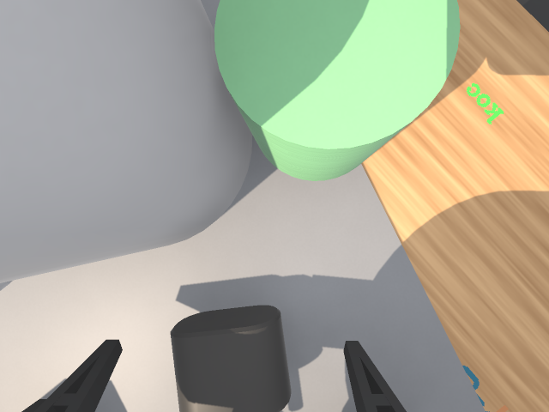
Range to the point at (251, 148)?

11 centimeters

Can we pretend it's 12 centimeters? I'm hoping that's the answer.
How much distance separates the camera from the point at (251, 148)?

11 centimeters

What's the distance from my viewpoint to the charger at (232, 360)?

8 centimeters

